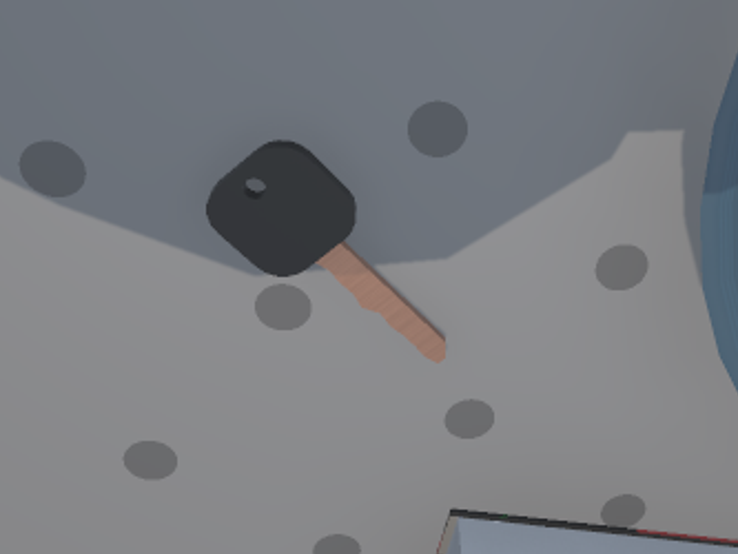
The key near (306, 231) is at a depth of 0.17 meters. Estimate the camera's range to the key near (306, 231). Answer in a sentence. It's 0.17 meters away.
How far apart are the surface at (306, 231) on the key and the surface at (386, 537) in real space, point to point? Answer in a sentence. It comes to 0.08 meters.
